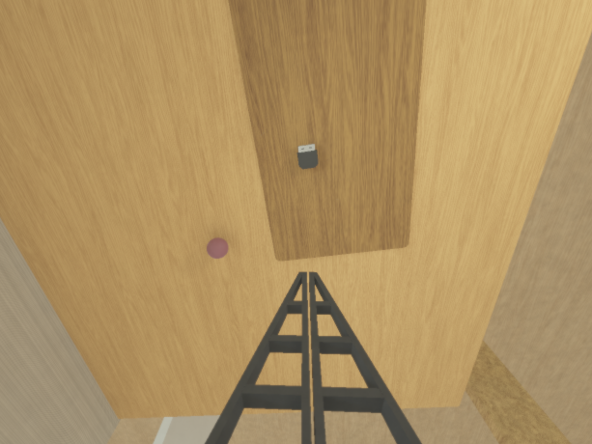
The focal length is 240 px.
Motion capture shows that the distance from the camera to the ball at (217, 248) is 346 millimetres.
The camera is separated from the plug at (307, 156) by 312 millimetres.
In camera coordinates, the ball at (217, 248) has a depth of 346 millimetres.
